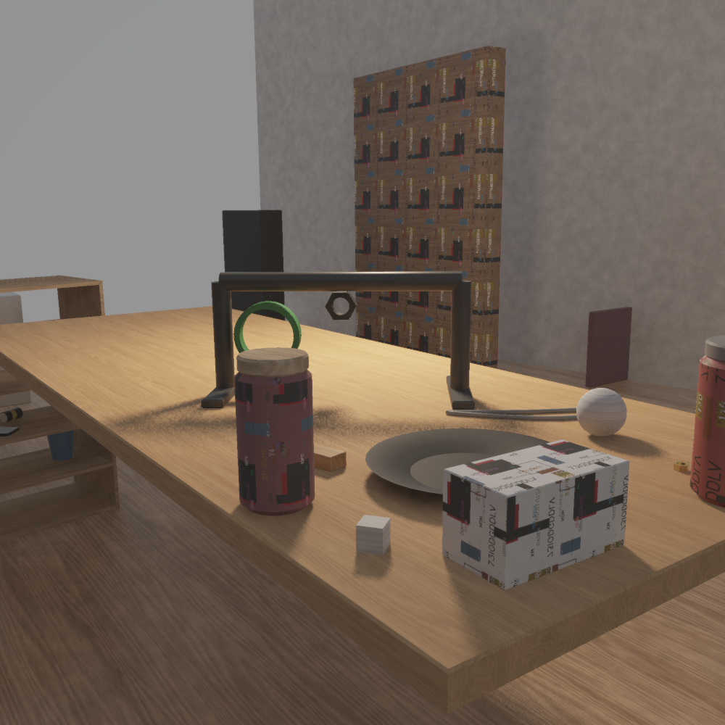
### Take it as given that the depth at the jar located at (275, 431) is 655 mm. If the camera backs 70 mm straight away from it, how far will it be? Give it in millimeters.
Going by the figure you gave, it's 725 mm.

